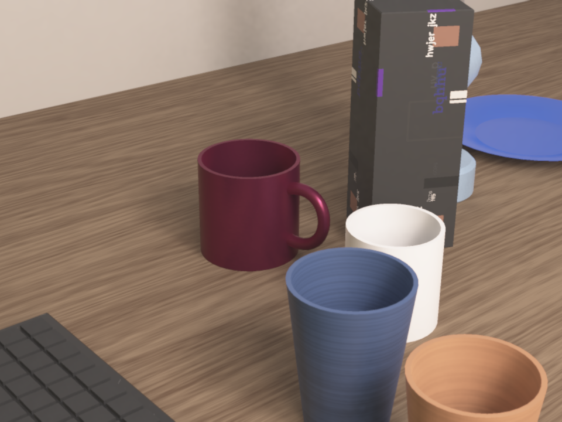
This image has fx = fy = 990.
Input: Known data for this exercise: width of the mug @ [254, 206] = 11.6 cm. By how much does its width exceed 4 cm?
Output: 7.6 cm
